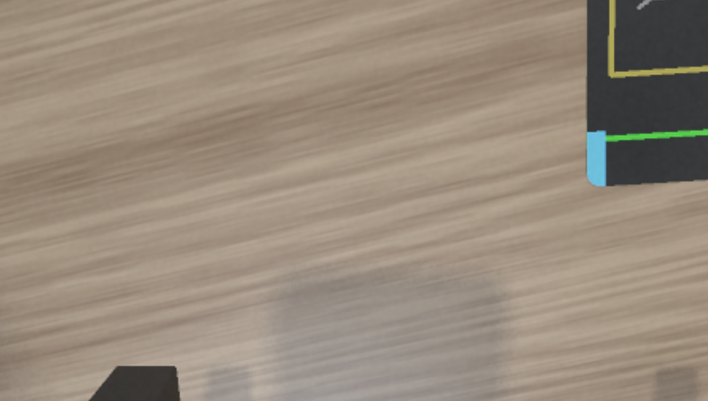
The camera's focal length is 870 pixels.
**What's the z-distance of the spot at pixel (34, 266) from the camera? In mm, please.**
202 mm

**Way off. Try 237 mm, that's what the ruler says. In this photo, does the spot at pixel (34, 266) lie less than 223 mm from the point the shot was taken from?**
No

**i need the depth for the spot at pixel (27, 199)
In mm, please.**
231 mm

